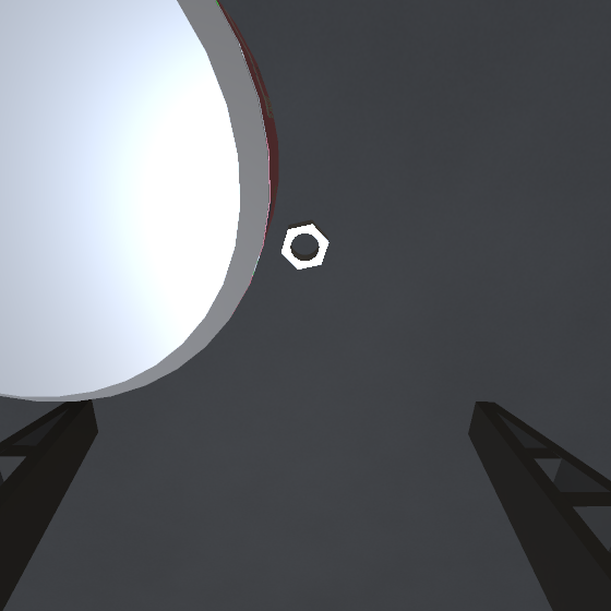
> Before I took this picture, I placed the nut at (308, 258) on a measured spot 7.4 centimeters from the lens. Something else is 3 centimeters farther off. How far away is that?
10.4 centimeters
